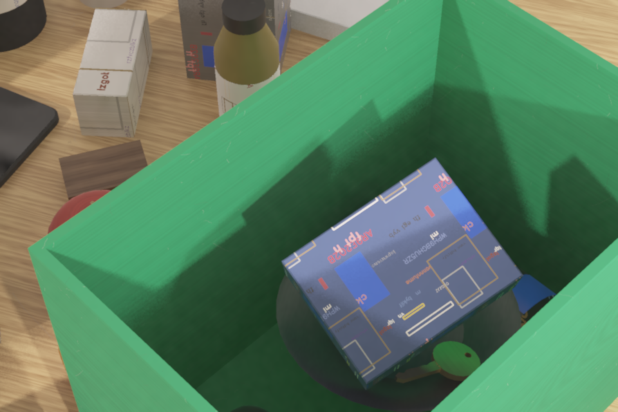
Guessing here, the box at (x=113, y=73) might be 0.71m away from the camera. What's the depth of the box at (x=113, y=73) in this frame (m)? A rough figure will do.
0.89m
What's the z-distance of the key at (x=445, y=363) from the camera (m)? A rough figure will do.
0.65m
